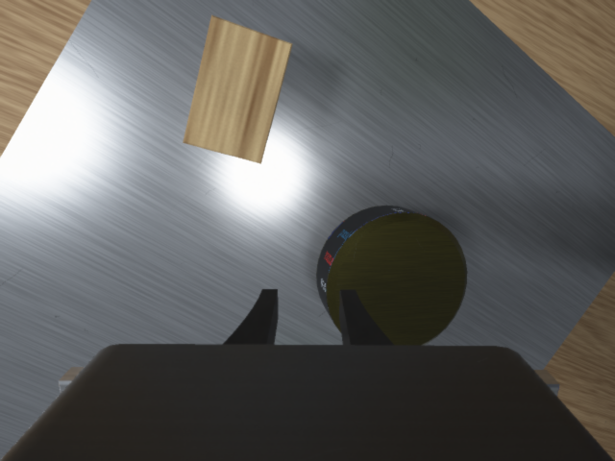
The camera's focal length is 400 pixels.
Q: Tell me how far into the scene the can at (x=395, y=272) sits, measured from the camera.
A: 22 centimeters
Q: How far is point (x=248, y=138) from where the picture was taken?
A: 18 centimeters
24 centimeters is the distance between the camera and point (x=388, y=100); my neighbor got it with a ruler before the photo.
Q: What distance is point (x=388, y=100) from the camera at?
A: 24 centimeters
